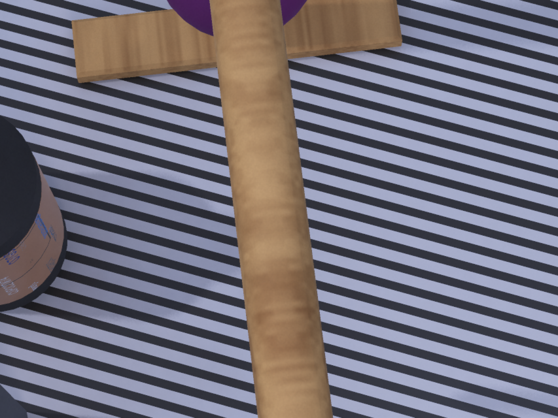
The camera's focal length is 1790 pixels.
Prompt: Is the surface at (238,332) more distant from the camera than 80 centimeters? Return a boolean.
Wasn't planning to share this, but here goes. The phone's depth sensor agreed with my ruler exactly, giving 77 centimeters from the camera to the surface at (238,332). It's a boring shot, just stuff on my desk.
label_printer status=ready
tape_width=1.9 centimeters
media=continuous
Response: false

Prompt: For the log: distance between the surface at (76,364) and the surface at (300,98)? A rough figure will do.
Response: 15 centimeters

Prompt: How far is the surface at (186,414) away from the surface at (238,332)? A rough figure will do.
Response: 4 centimeters

